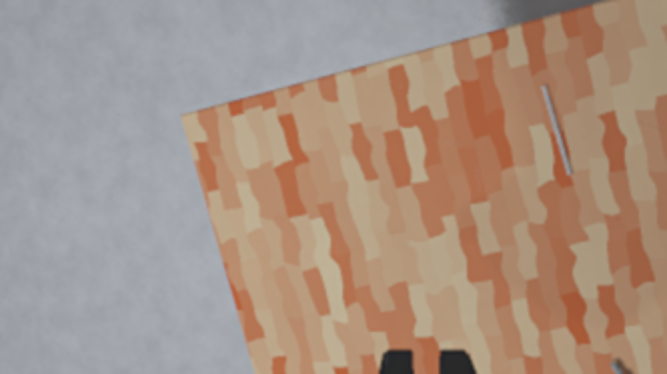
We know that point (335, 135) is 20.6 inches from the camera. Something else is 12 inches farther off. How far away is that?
It works out to 32.6 inches.
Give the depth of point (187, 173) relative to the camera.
Depth: 60.8 inches.
